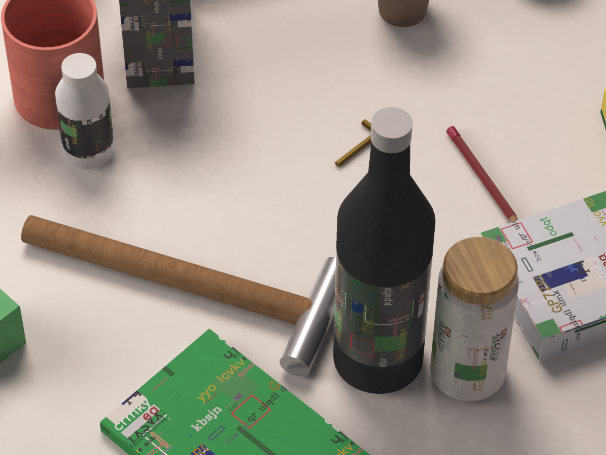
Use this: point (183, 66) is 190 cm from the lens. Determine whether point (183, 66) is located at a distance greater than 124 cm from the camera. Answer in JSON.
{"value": true}
